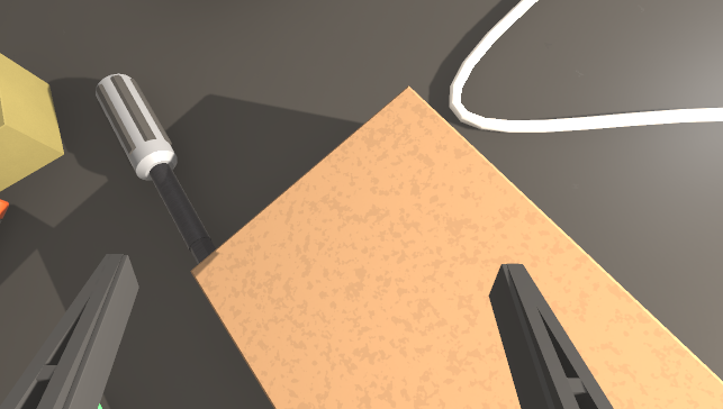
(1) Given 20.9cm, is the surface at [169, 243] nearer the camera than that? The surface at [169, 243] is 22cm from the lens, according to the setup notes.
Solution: No
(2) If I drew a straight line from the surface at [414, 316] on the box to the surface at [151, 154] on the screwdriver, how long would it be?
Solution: 13.5cm
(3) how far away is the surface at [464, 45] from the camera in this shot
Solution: 21.5cm
